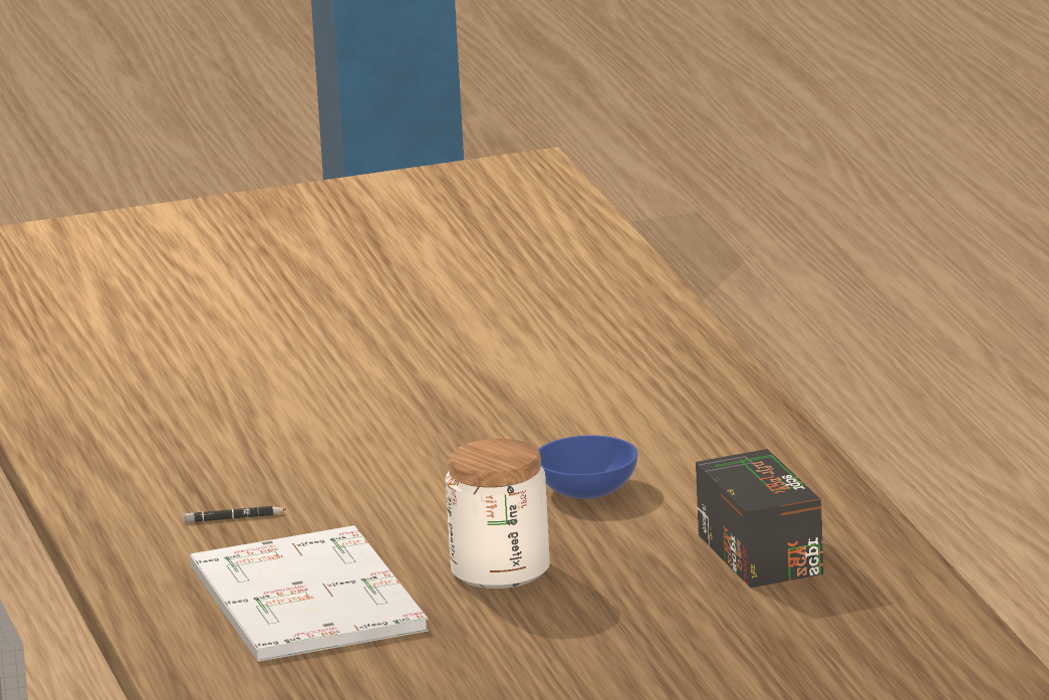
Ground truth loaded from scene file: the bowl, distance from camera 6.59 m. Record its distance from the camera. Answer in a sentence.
Relative to the camera, the bowl sits at a depth of 6.59 m.
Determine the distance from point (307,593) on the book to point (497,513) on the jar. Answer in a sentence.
A straight line from point (307,593) on the book to point (497,513) on the jar would be 0.24 m long.
